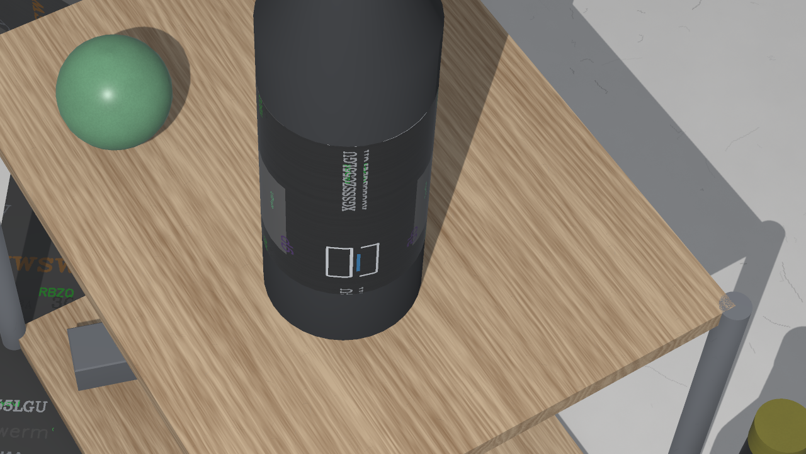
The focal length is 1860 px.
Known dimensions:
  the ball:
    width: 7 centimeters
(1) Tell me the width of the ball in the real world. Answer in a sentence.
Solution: The stated value is 7 centimeters.
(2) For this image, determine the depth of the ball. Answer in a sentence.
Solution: It's 112 centimeters away.
